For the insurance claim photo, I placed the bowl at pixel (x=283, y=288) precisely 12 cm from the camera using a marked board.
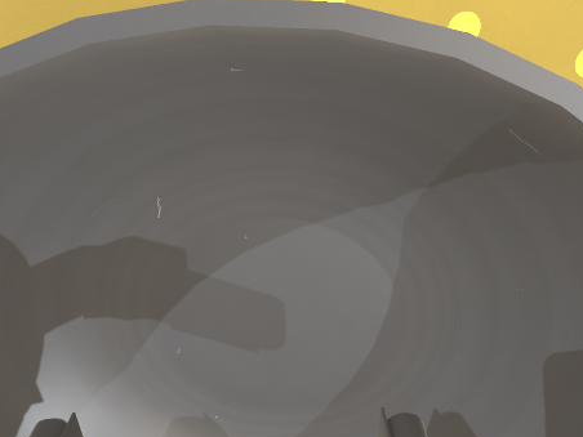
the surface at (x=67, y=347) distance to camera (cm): 12
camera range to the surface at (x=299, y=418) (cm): 14
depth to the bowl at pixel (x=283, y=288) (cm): 12
